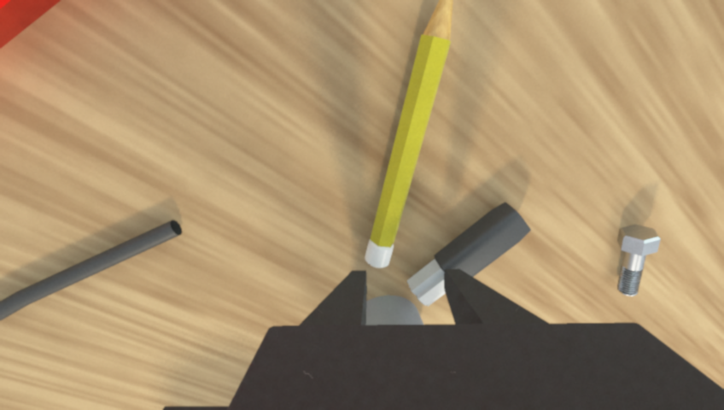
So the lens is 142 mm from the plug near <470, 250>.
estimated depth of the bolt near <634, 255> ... 163 mm.
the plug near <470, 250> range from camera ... 142 mm.
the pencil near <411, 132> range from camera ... 119 mm.
